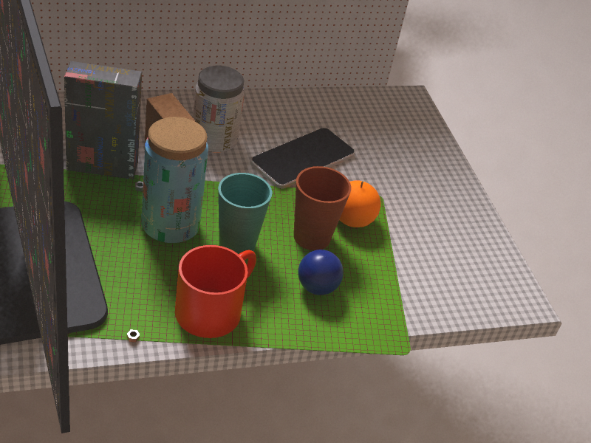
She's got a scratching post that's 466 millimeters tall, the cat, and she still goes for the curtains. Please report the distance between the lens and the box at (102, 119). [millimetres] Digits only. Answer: 1209
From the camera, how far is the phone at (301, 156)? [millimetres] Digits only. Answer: 1356
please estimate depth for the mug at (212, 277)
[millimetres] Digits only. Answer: 1130
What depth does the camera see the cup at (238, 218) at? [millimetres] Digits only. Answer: 1136
